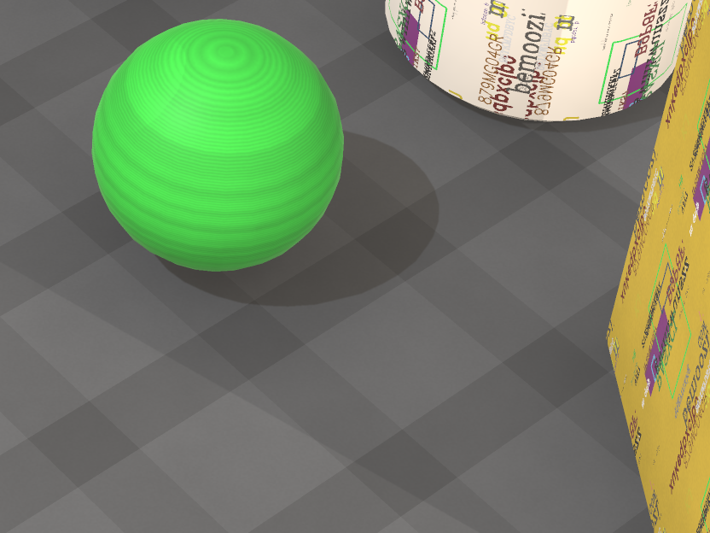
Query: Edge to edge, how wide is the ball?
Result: About 65 millimetres.
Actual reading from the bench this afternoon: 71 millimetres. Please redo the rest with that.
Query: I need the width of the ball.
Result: 71 millimetres.
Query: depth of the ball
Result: About 722 millimetres.
